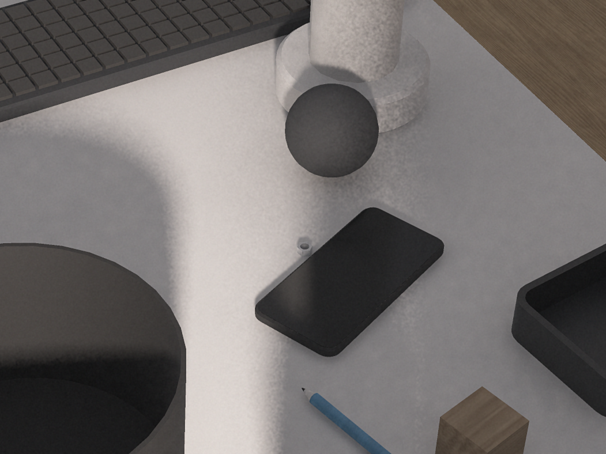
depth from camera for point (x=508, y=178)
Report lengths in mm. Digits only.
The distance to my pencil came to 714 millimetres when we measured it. 1220
